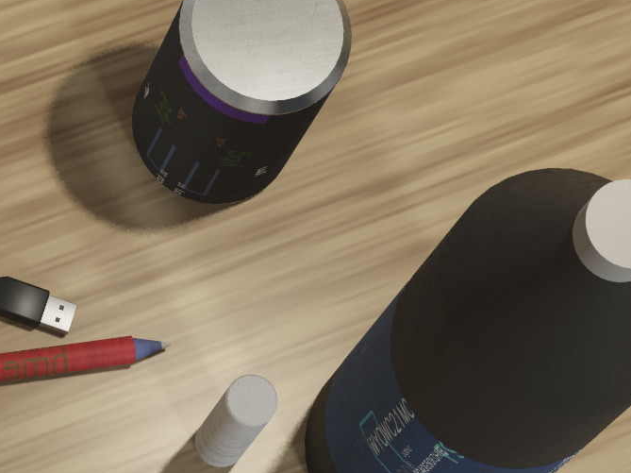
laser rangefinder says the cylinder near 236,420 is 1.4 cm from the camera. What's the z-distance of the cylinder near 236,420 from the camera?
That 1.4 cm doesn't fit this picture. I'd estimate 1.4 m.
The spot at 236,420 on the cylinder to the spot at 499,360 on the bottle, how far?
0.2 m.
